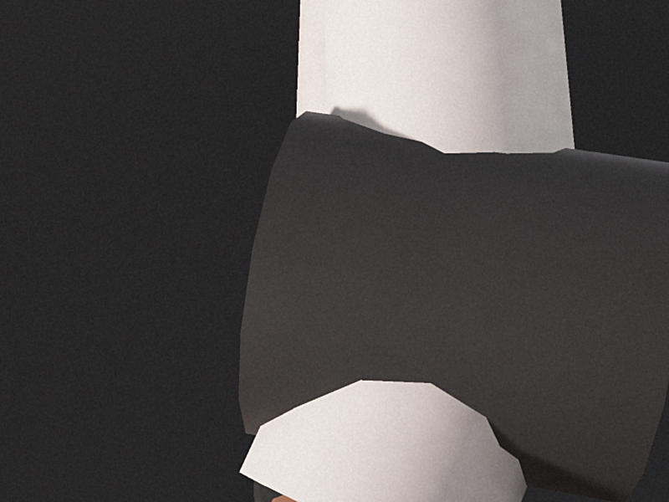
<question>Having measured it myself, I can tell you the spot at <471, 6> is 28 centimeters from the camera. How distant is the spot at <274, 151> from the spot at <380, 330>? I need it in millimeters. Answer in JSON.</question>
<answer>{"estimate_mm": 849}</answer>
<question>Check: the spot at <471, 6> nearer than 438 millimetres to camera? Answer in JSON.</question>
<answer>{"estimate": true}</answer>
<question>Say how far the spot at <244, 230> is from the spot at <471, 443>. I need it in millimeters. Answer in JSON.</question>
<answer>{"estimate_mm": 755}</answer>
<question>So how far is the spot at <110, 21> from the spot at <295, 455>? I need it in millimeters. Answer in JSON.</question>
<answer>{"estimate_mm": 1103}</answer>
